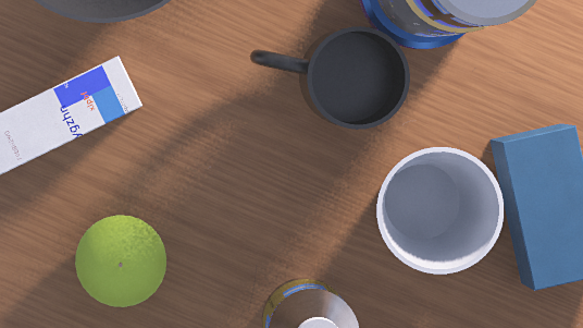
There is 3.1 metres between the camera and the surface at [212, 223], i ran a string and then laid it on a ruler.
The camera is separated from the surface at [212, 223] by 3.1 metres.
